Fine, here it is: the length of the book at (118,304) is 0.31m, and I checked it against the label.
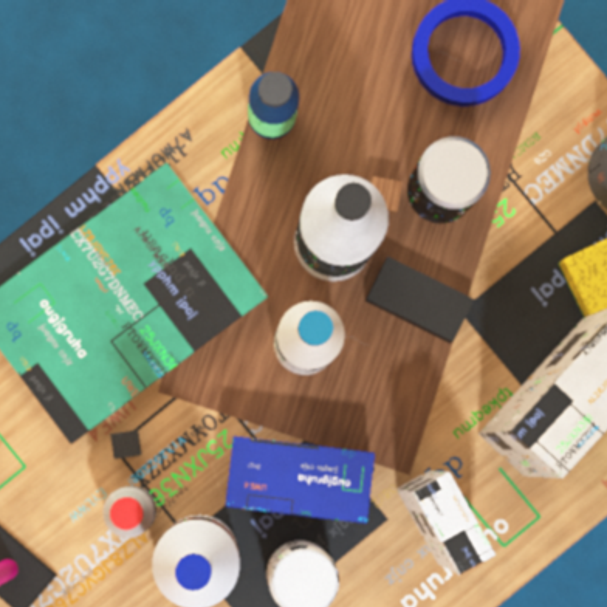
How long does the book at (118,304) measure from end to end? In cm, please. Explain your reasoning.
Physical size = 31.0 cm (your figure)
No estimate is needed, so the answer is 31.0 cm.
